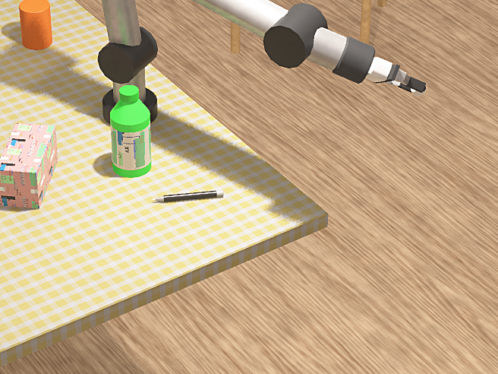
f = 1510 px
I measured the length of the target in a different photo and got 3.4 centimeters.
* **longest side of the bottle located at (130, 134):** 15 centimeters
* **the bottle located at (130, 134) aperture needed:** 6 centimeters
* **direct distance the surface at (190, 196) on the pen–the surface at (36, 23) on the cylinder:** 53 centimeters
